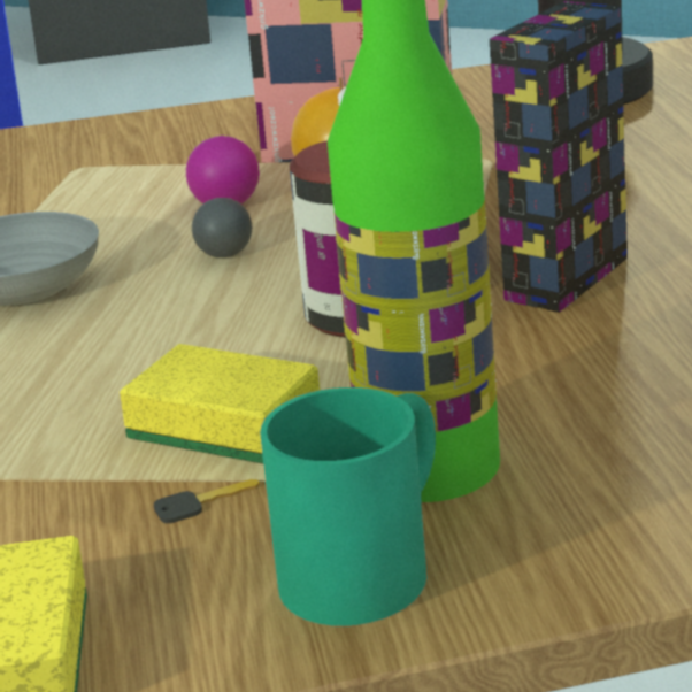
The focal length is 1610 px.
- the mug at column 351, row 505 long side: 0.108m.
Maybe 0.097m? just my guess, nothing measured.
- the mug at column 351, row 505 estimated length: 0.108m.
